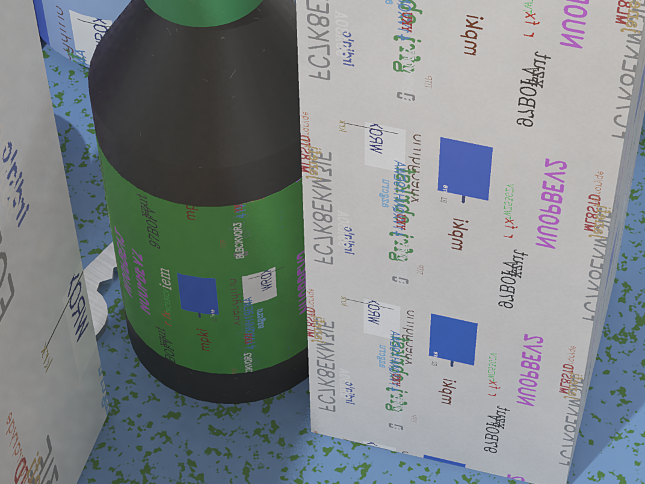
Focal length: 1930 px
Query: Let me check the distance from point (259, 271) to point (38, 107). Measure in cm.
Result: Roughly 8.6 centimetres
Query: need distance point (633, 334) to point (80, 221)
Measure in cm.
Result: Roughly 16.3 centimetres
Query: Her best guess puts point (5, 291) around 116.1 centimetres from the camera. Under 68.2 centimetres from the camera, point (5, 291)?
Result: Yep
